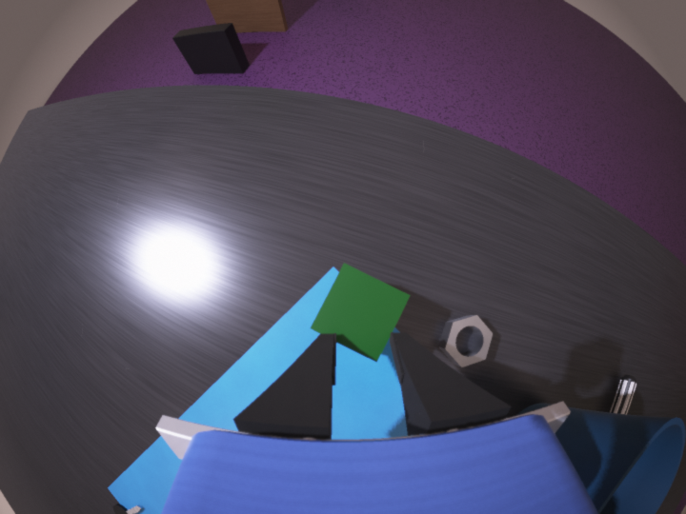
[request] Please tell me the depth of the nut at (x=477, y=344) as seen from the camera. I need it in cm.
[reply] 14
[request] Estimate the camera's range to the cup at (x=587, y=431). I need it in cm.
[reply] 7
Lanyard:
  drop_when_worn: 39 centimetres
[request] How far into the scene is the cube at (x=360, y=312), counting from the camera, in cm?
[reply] 12
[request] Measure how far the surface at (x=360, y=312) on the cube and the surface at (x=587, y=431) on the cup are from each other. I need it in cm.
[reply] 13
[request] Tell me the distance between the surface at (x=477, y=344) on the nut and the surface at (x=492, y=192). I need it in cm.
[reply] 10
